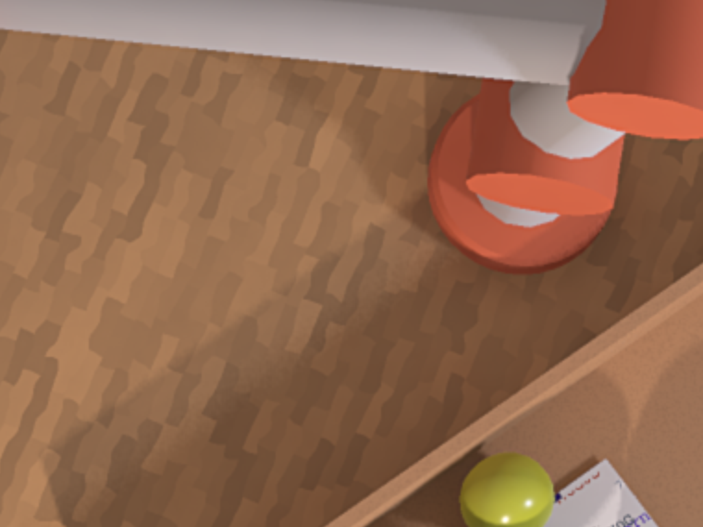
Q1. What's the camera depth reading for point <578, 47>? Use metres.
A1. 3.55 m

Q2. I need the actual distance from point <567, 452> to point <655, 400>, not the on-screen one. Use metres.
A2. 0.07 m

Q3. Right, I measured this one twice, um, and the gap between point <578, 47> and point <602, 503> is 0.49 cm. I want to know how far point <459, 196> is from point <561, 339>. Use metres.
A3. 0.12 m

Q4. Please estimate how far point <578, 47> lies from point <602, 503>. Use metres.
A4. Roughly 0.49 m. The 0.49 cm figure must have the wrong number or unit.

